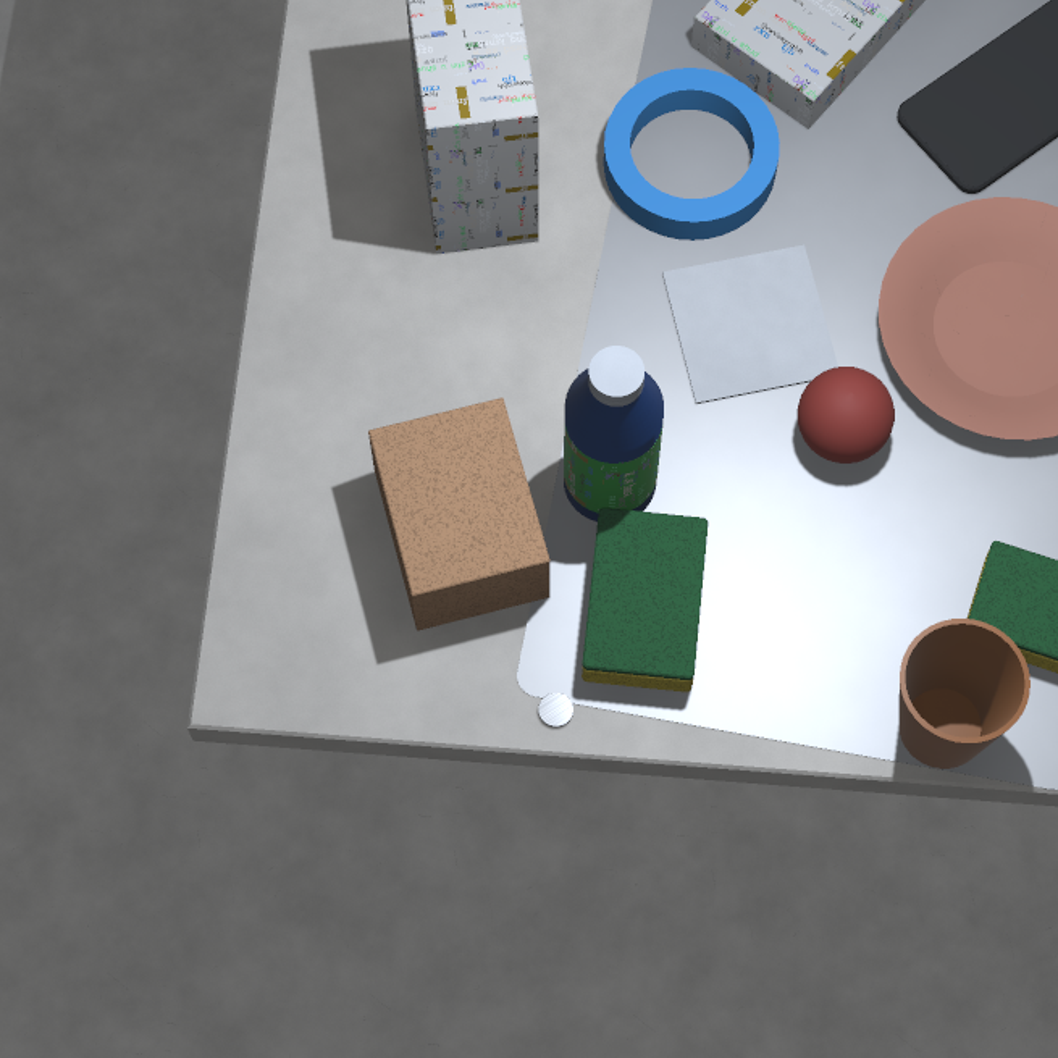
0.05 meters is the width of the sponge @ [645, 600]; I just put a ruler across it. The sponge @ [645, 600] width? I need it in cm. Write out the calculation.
True span = 5.0 cm, as given
There's nothing to calculate: the width is 5.0 cm.
